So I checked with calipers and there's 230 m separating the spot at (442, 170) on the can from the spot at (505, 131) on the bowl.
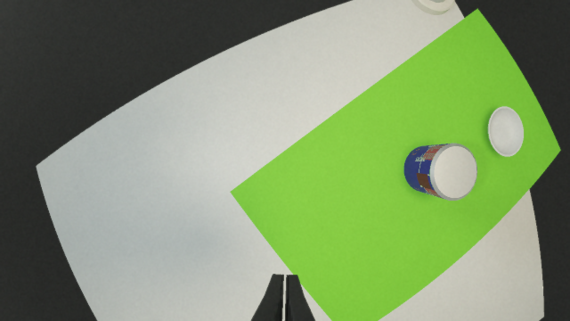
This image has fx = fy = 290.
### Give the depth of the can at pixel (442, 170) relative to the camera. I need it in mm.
~330mm

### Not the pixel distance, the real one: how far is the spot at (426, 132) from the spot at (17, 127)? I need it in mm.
~2148mm

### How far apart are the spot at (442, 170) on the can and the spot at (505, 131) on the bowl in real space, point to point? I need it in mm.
That 230 m doesn't fit this picture. I'd estimate 230mm.

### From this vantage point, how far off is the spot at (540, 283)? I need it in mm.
~422mm

